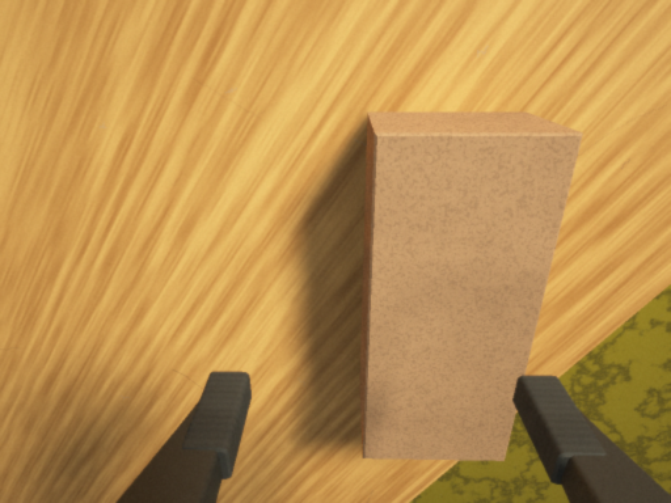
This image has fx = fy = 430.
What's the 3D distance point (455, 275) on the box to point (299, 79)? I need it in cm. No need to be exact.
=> about 9 centimetres
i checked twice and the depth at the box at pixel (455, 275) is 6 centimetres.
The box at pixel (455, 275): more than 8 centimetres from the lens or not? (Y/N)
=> N
